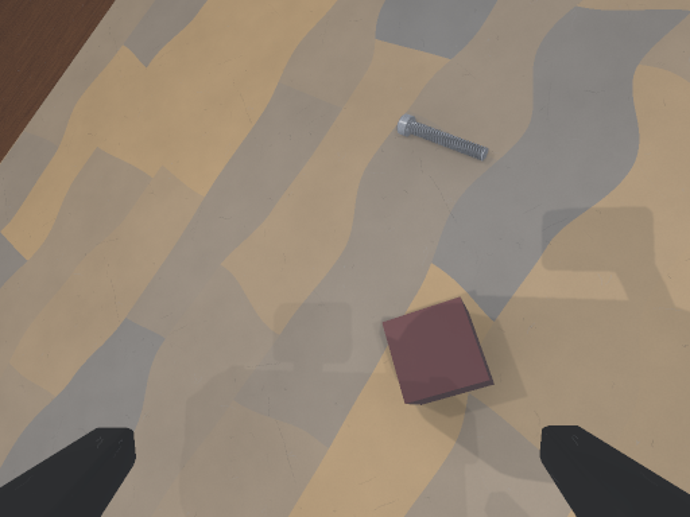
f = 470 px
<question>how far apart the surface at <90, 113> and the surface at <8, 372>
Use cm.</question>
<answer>about 21.4 cm</answer>
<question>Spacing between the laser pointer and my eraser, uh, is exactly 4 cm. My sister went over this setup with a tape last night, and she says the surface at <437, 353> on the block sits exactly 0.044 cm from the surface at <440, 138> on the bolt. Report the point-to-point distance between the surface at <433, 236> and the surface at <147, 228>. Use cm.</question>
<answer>about 20.5 cm</answer>
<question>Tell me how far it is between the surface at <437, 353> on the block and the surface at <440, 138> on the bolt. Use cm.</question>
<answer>That 0.044 cm doesn't fit this picture. I'd estimate 12.8 cm.</answer>
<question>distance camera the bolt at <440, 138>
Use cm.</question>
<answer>about 27.1 cm</answer>
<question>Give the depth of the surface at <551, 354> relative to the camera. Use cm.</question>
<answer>about 22.7 cm</answer>
